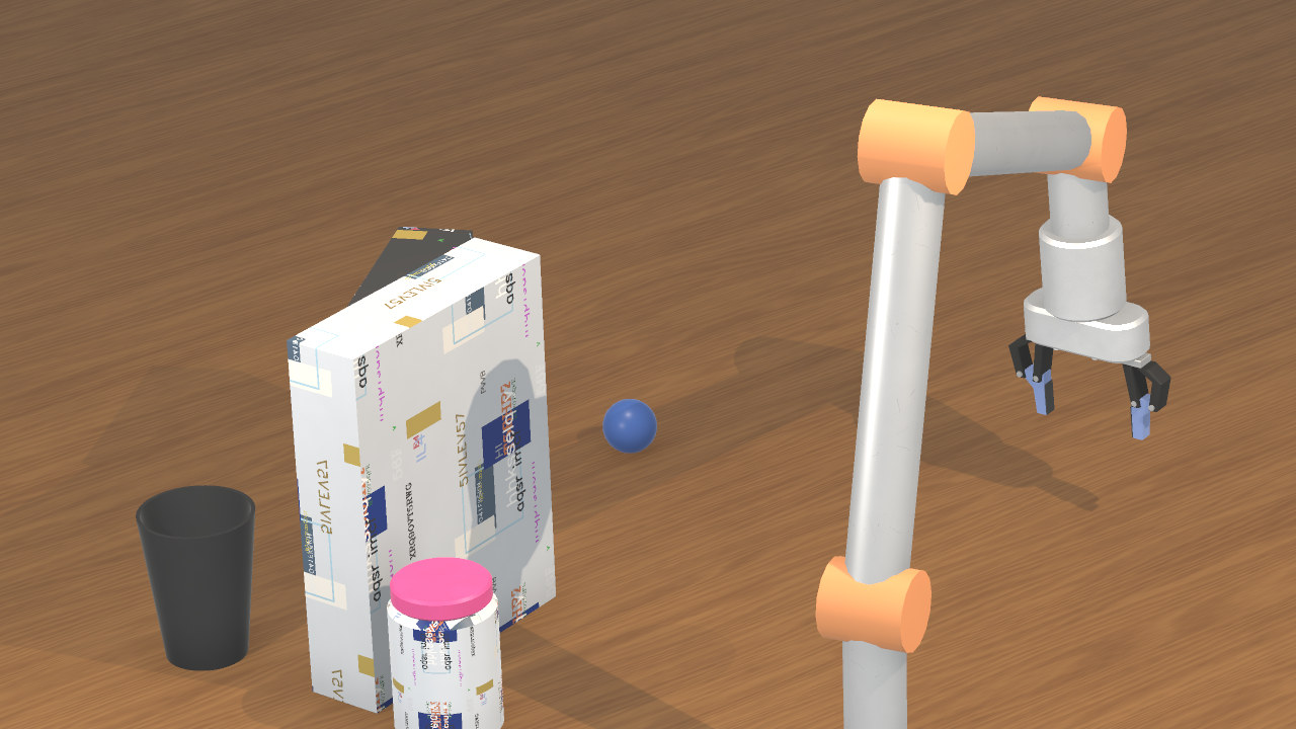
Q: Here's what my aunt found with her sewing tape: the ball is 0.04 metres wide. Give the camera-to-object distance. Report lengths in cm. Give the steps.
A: Real size = 4.0 cm, as given
Edges: (602, 426), (656, 426)
Size in pixels = 656 − 602 = 54 px
Focal length ≈ 4520 px
Distance from the camera = focal length × real size / size in pixels = 4520 × 4.0 / 54 = 334.8 cm
